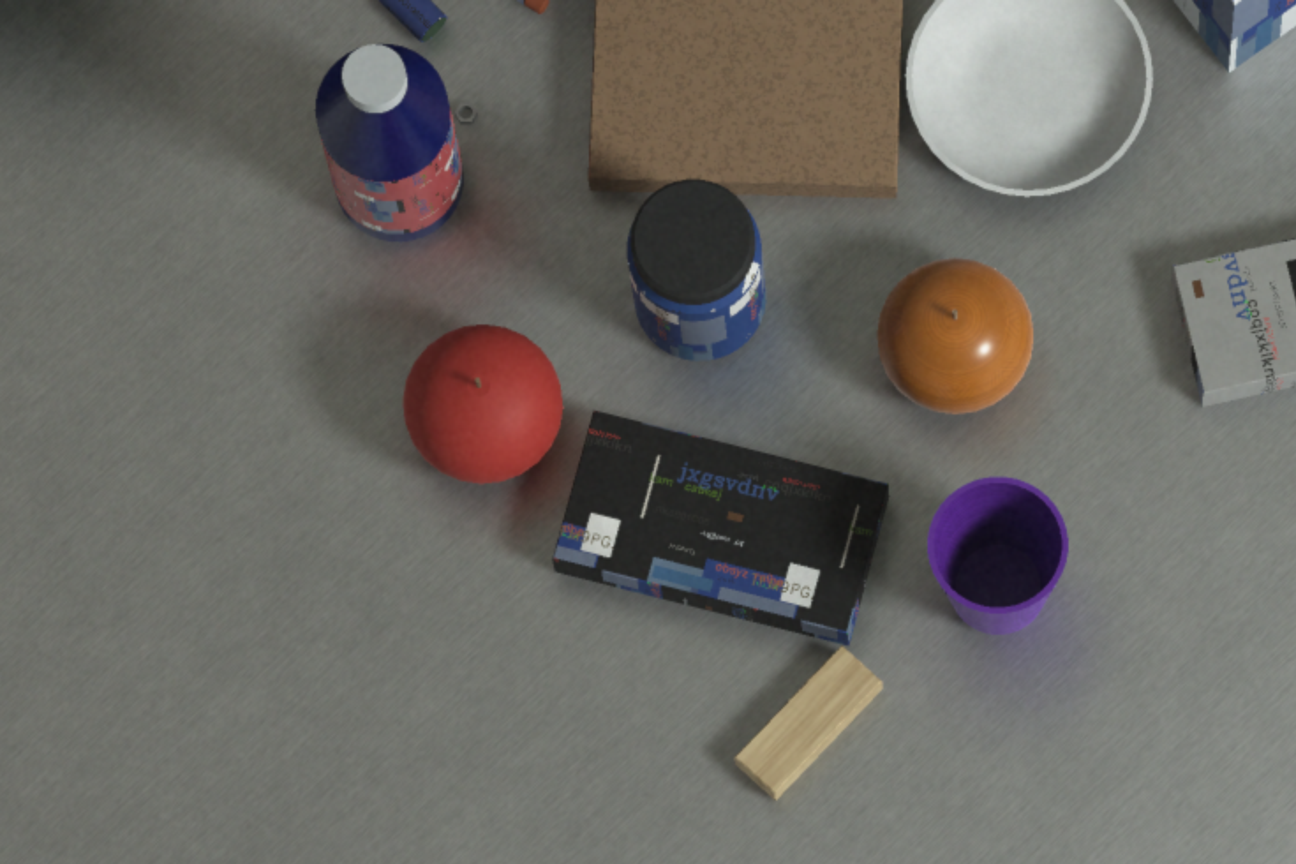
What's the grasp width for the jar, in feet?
0.2 feet
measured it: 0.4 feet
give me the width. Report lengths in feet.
0.4 feet
